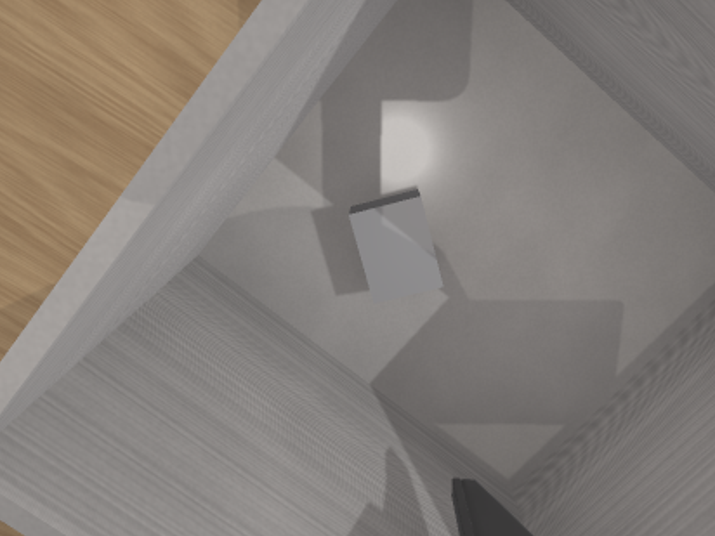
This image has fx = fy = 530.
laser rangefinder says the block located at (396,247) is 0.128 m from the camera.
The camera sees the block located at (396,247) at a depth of 0.128 m.
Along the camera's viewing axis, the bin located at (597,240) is 0.135 m out.
